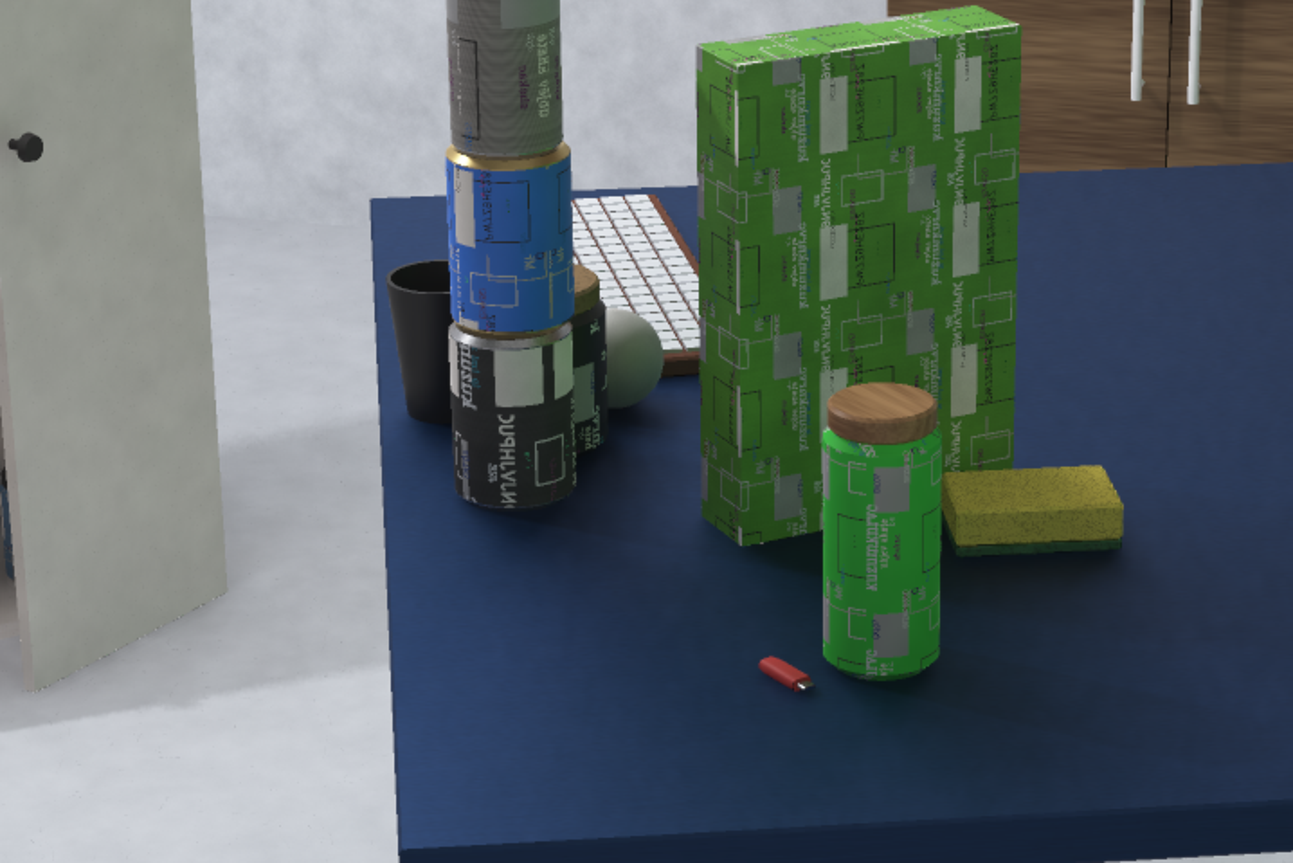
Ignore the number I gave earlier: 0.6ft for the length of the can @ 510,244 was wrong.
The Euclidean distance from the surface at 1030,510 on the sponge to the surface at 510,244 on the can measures 1.1ft.
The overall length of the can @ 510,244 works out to 0.4ft.
